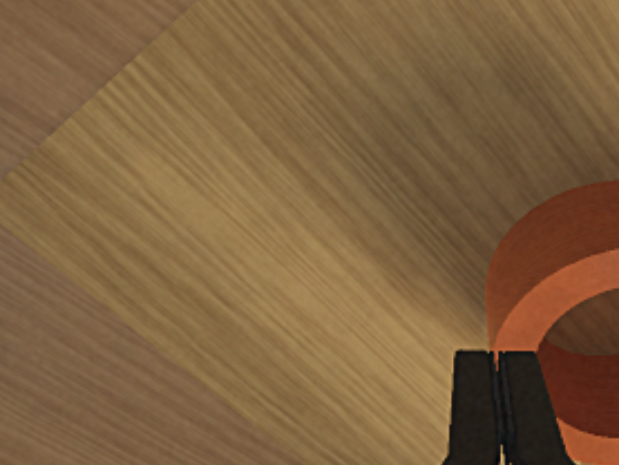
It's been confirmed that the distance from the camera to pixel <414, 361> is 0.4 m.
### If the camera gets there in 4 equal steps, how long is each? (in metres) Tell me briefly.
That comes to 0.1 m.

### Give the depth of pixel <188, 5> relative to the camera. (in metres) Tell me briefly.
It's 0.313 m away.

